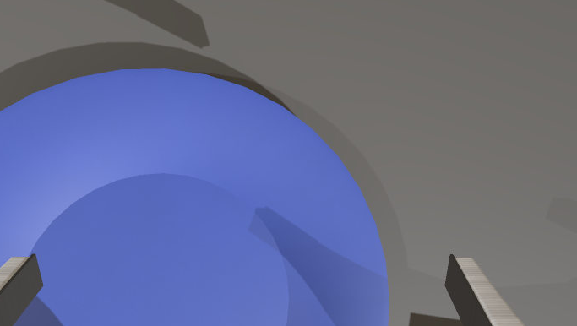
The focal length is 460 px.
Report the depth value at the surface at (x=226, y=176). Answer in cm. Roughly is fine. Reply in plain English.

The surface at (x=226, y=176) sits about 17 cm away.

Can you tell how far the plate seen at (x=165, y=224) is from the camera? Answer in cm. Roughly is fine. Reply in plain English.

17 cm.

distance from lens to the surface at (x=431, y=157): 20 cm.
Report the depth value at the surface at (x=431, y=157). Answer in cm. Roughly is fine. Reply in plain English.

The camera is 20 cm from the surface at (x=431, y=157).

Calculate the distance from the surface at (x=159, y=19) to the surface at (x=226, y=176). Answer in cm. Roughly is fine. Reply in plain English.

It comes to 7 cm.

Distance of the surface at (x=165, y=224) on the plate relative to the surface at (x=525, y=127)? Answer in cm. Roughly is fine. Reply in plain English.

I get 16 cm.

